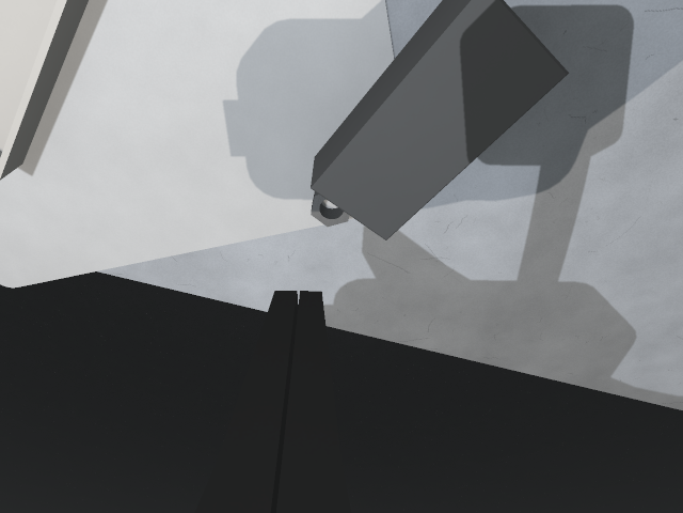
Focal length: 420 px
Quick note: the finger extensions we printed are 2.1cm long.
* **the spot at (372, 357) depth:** 175.4cm
